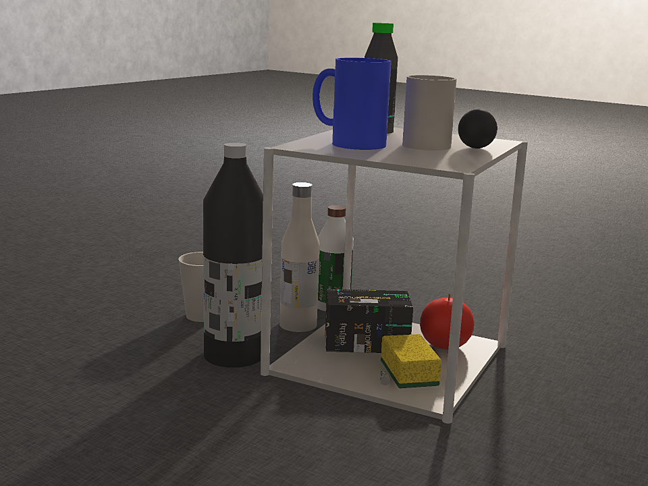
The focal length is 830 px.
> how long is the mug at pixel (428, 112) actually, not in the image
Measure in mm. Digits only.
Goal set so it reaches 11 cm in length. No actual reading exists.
96
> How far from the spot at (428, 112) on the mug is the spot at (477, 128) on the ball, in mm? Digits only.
69
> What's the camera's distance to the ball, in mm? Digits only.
1084
